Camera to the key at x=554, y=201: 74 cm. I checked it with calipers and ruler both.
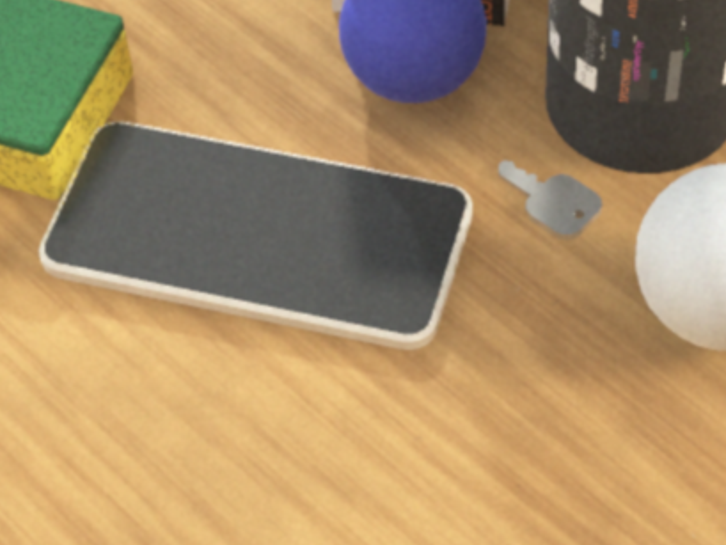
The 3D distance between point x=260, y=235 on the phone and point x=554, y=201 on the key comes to 11 cm.
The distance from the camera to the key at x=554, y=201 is 74 cm.
